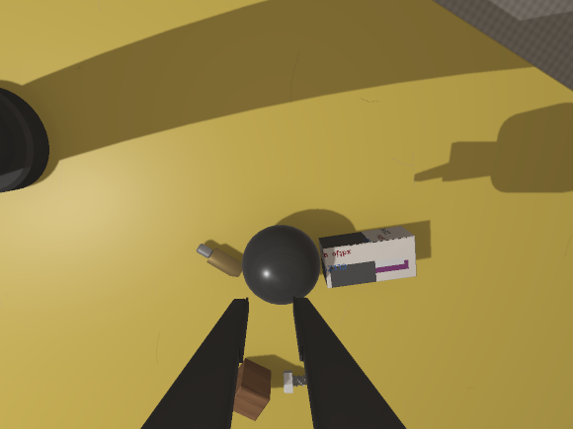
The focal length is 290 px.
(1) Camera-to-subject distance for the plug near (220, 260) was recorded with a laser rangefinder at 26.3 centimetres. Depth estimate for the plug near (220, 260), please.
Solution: 26.3 centimetres.
